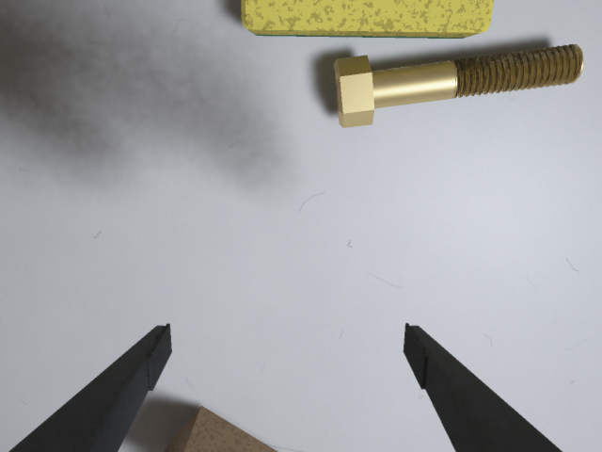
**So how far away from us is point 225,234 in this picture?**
22.3 cm

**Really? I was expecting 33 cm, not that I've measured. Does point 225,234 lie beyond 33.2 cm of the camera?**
no

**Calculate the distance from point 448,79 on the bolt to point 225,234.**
12.7 cm

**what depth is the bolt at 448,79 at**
17.5 cm

